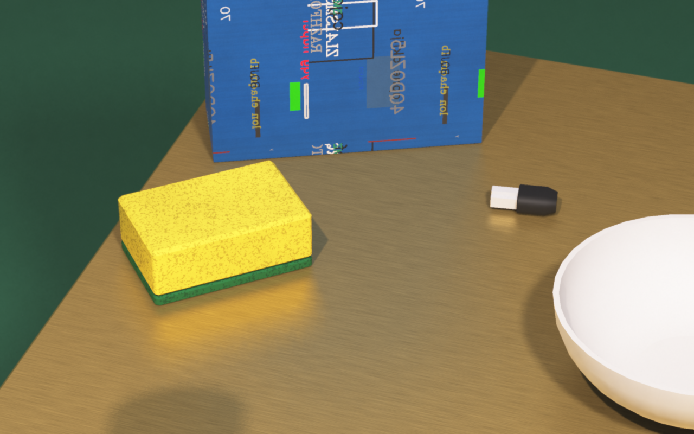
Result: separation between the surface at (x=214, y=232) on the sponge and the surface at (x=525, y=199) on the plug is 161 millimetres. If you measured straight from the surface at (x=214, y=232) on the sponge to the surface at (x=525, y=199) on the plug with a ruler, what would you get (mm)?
161 millimetres
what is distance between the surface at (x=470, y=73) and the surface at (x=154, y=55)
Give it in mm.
approx. 1232 millimetres
